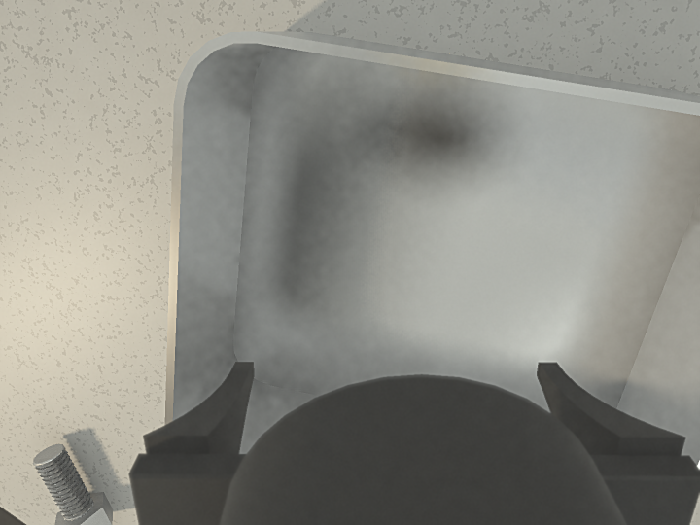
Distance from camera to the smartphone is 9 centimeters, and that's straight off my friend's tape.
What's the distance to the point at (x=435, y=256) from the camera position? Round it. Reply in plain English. Seen from the camera, the point at (x=435, y=256) lies at a depth of 30 centimeters.
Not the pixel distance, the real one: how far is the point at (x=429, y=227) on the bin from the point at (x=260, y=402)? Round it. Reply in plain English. The direct distance between the point at (x=429, y=227) on the bin and the point at (x=260, y=402) works out to 14 centimeters.
